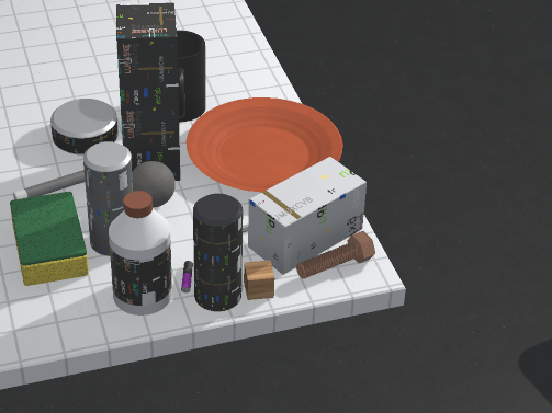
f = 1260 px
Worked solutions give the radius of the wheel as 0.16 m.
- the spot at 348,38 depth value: 3.5 m
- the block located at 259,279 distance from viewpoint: 1.4 m
